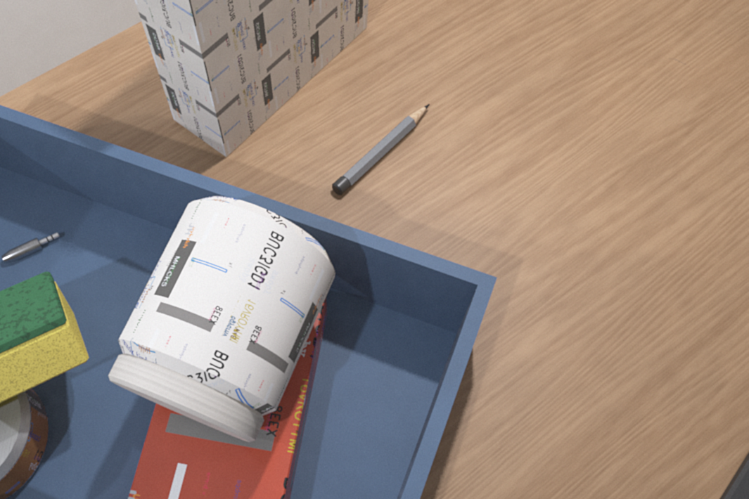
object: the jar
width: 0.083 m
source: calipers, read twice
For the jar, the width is 0.083 m.
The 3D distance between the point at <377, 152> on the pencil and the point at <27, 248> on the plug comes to 0.257 m.
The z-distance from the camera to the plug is 0.465 m.
